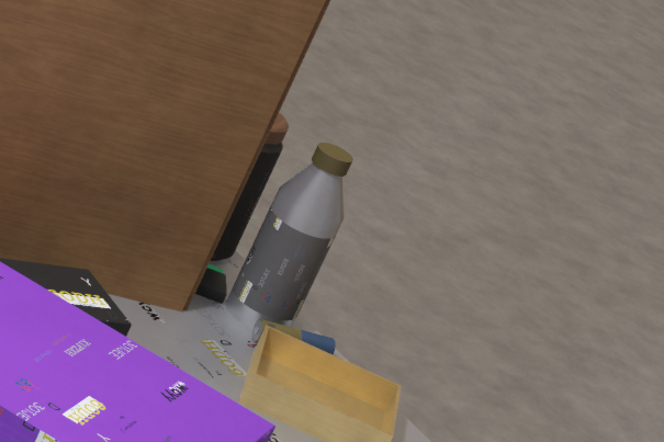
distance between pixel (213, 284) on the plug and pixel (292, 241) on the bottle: 0.09 m.
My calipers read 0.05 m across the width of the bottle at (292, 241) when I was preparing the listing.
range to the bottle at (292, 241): 2.02 m.
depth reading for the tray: 1.99 m.
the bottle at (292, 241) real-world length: 0.15 m.
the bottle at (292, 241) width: 0.05 m.
